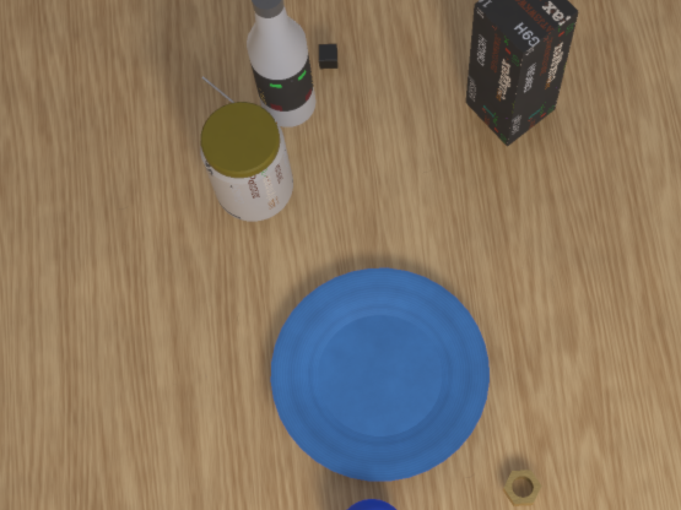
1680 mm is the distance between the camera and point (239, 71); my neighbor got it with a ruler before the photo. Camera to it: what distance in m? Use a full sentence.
Along the camera's viewing axis, point (239, 71) is 1.68 meters out.
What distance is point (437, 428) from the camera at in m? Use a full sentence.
The camera sees point (437, 428) at a depth of 1.51 meters.
